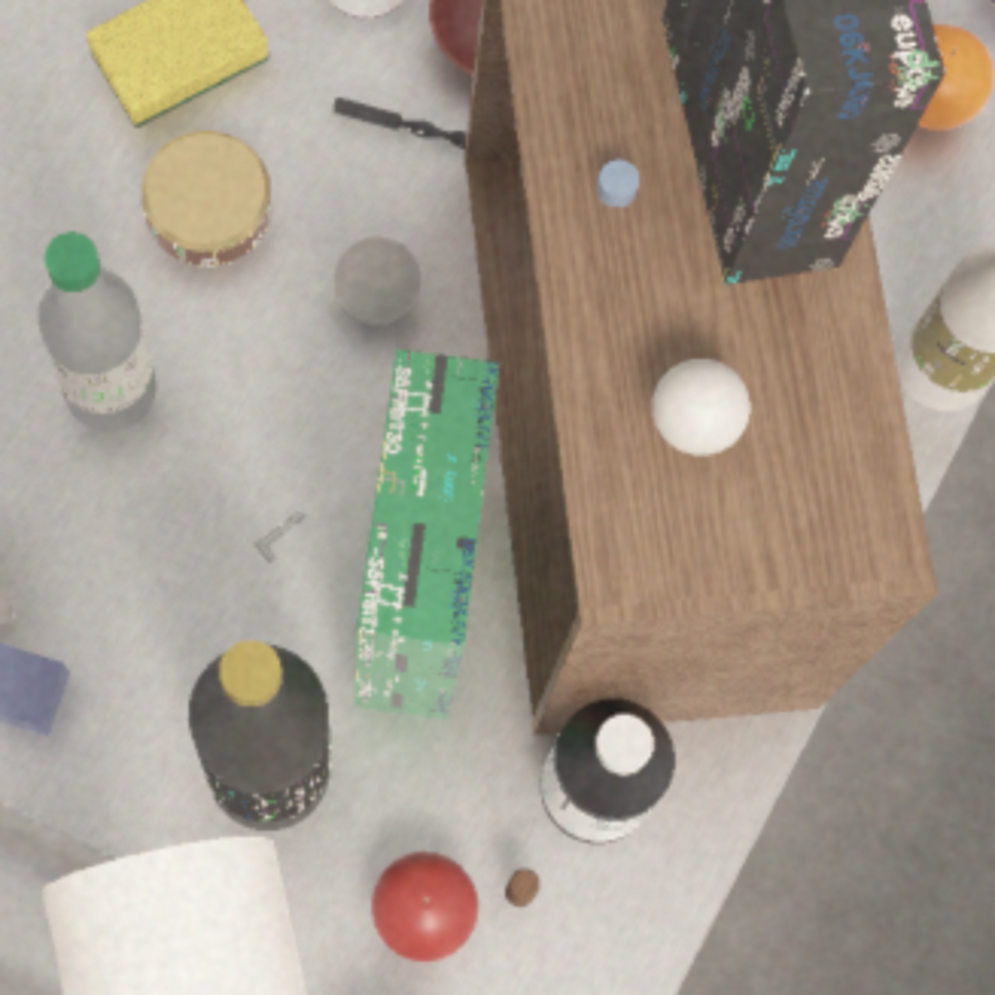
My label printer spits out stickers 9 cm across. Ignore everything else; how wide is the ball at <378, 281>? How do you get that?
Distance ~ 149.4 cm
Endpoints: (336, 281), (418, 281)
Size in pixels = 418 - 336 = 82 px
Focal length ~ 2350 px
Real size = distance * size in pixels / focal length = 149.4 * 82 / 2350 = 5.2 cm
